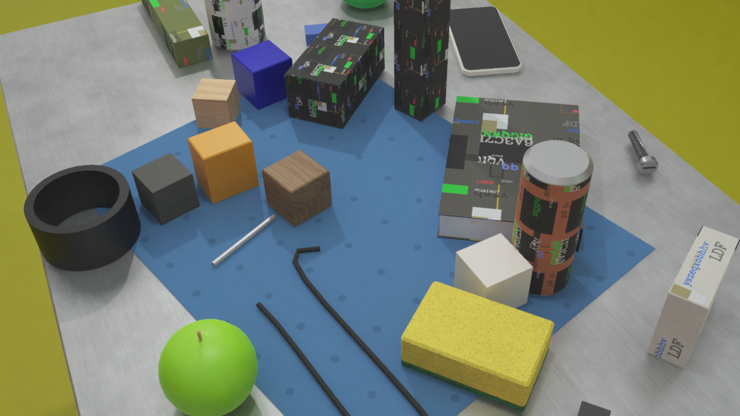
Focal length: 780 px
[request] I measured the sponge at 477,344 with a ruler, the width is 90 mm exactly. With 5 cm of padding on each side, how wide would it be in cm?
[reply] 19
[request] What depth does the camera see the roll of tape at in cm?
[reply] 93.3
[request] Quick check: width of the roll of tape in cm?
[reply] 10.9
